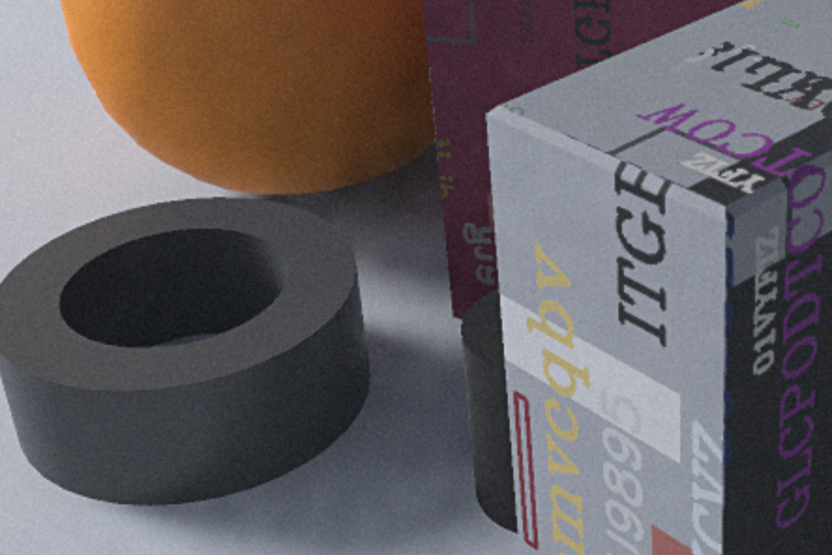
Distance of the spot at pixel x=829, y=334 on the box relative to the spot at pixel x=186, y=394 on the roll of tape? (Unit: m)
0.099

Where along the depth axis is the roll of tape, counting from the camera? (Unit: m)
0.204

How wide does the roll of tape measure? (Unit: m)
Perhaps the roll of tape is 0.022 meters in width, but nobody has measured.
0.049

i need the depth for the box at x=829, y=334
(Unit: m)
0.136

